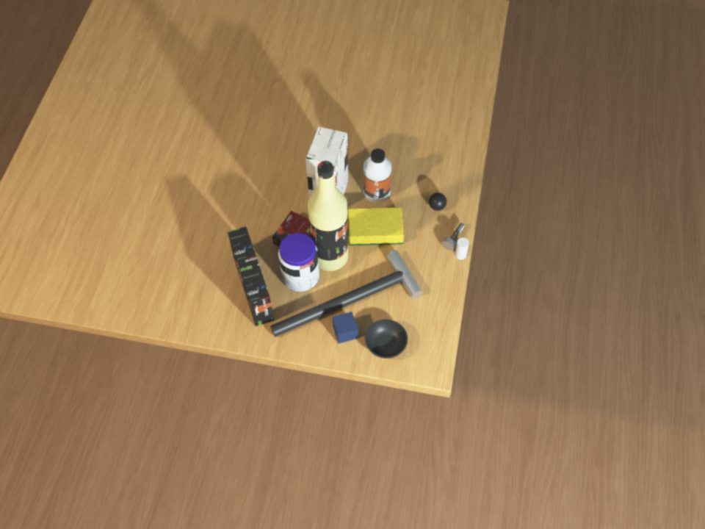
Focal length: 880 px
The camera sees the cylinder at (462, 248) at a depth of 5.9 ft.
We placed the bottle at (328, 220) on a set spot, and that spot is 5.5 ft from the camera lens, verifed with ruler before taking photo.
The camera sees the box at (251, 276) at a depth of 5.6 ft.
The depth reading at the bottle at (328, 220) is 5.5 ft.
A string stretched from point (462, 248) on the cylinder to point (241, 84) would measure 2.3 ft.
